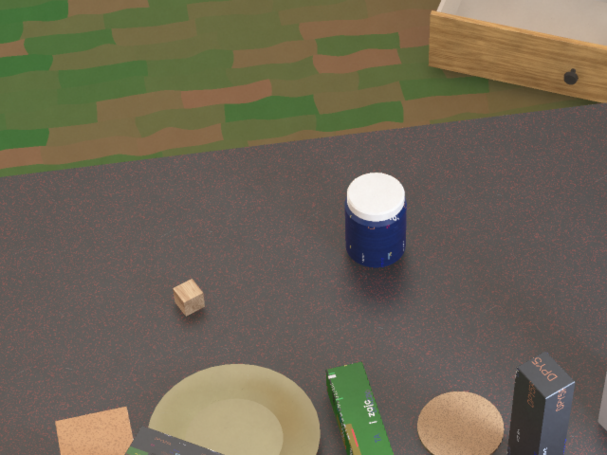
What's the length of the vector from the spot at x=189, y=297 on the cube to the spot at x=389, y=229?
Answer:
around 0.25 m
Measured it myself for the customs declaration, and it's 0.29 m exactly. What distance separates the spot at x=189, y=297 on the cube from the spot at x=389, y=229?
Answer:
0.29 m
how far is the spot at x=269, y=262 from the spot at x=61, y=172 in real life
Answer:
around 0.36 m
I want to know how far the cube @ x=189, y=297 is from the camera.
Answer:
around 2.27 m
